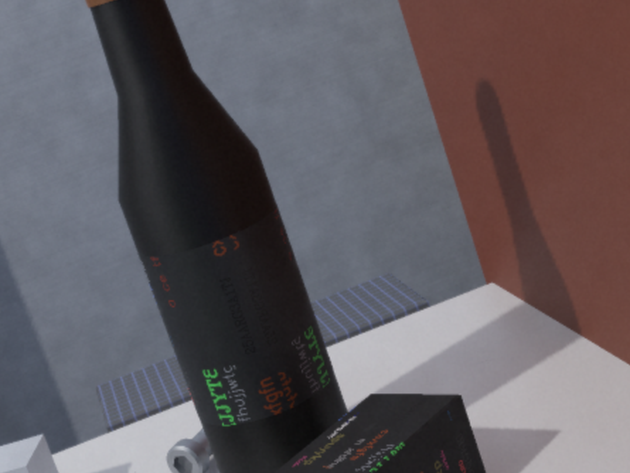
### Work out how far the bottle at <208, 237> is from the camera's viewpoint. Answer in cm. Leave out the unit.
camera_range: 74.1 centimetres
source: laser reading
74.1

